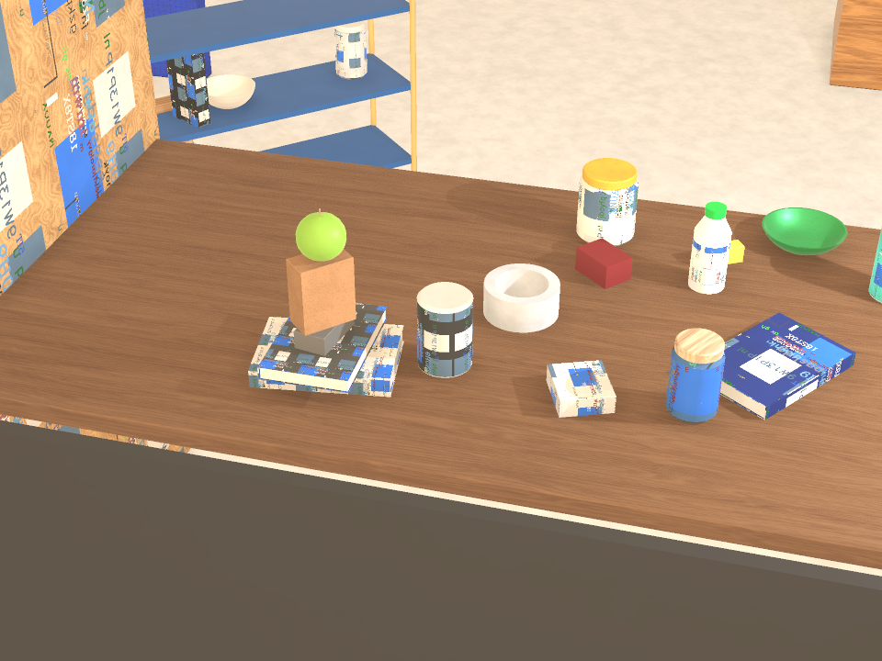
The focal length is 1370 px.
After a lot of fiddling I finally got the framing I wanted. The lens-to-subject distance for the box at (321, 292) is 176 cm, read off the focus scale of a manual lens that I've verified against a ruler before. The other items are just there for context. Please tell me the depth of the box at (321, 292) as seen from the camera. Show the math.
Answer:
Depth ≈ 176.0 cm (given)
So the depth is 176.0 cm.
